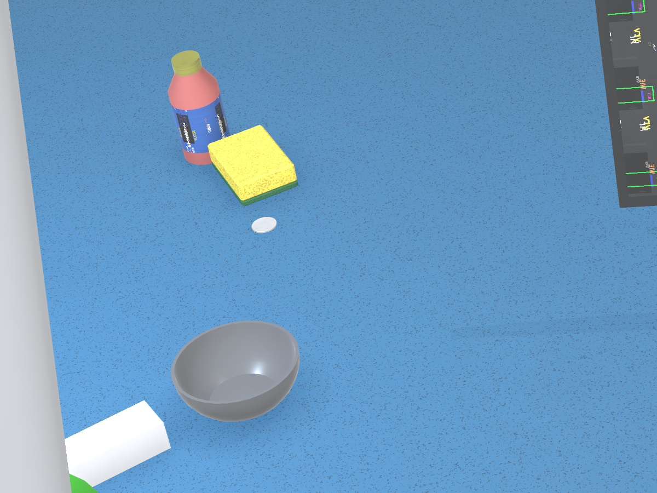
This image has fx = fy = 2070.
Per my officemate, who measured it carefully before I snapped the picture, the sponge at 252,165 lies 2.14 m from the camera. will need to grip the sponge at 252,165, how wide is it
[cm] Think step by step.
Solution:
Depth ≈ 214.0 cm, as given
Endpoints: (221, 177), (284, 153)
Size in the image = √((284 - 221)² + (177 - 153)²) = 67 px
Real size = depth · size in the image / focal length = 214.0 · 67 / 2070 = 6.9 cm
